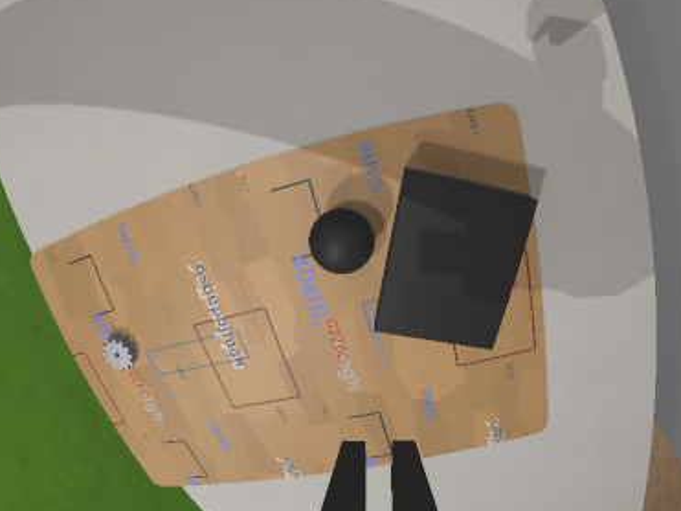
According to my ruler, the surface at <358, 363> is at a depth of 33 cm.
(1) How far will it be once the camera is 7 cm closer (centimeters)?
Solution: 26 cm
